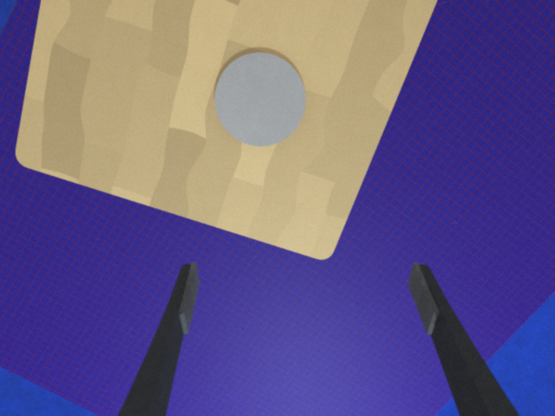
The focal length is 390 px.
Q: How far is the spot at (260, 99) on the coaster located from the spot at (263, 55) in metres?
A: 0.04
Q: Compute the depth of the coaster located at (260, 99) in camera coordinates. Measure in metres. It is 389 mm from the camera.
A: 0.389
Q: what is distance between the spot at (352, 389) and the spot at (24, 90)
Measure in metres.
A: 0.504
